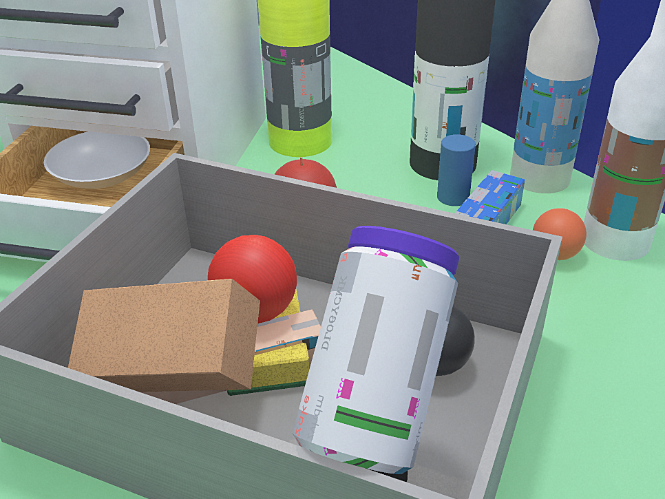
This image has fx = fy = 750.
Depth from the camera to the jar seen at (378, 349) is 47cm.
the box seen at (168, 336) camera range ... 58.5cm
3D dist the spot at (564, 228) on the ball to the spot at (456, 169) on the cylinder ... 15.3cm
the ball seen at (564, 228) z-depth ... 78.3cm
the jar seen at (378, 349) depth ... 47cm
